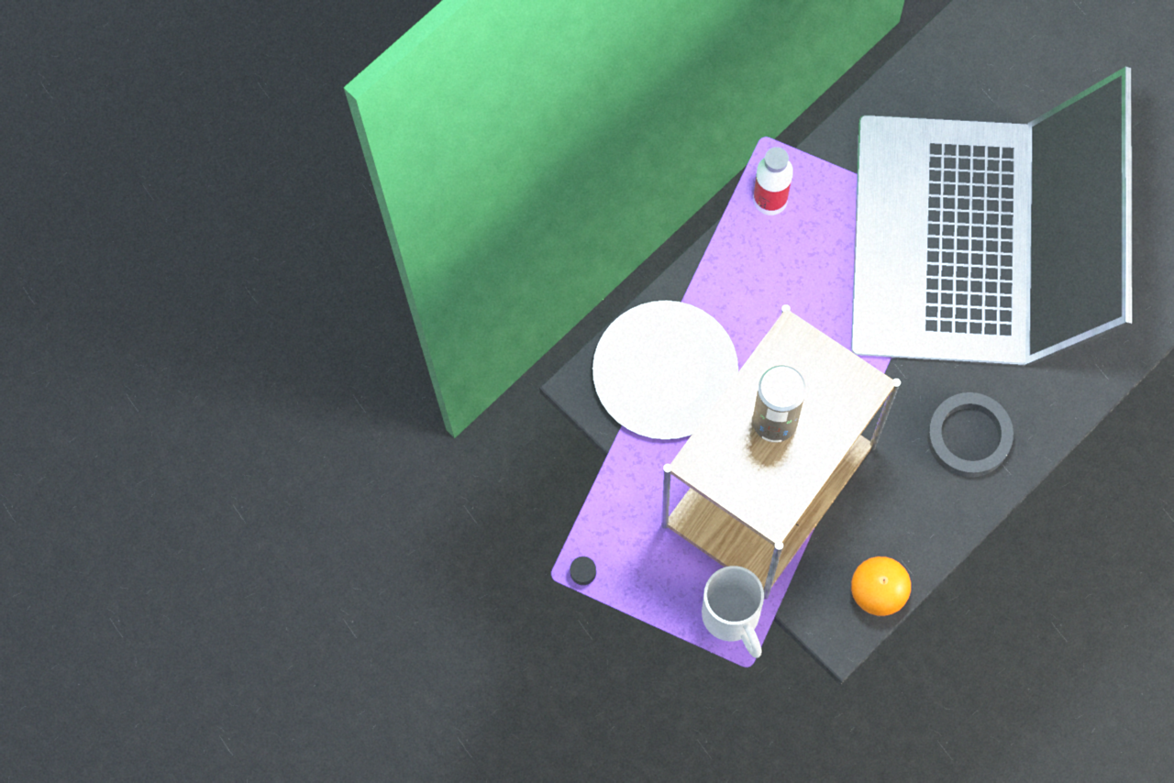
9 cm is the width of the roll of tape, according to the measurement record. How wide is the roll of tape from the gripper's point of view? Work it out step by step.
Actual span ≈ 9.0 cm (as stated)
There's nothing to calculate: the width is 9.0 cm.
